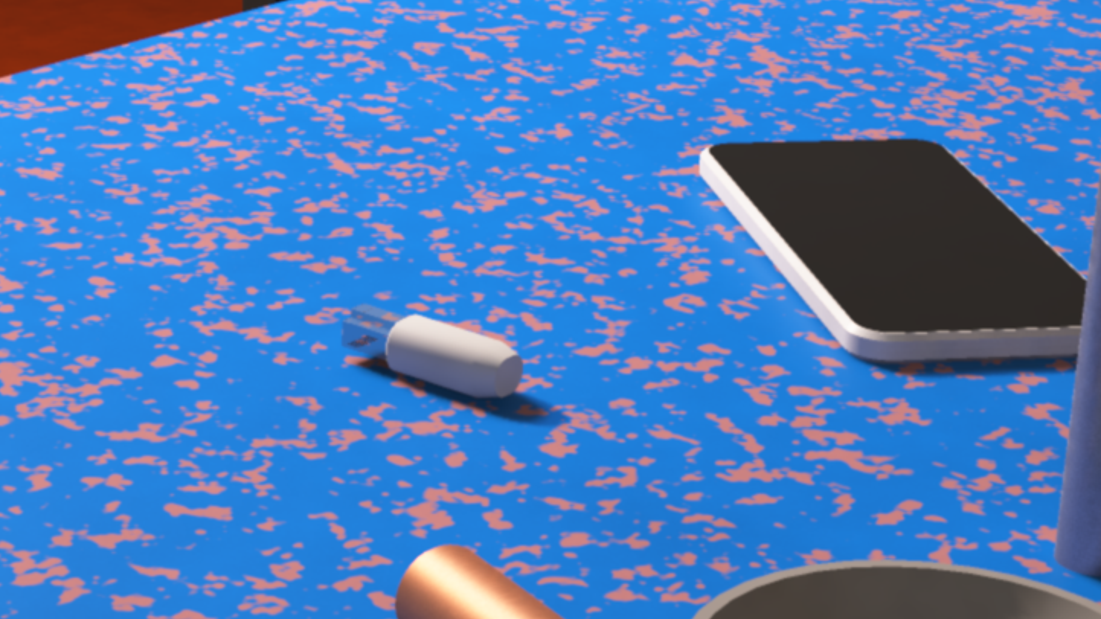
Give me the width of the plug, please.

1.4 centimetres

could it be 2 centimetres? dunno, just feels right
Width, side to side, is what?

1.4 centimetres

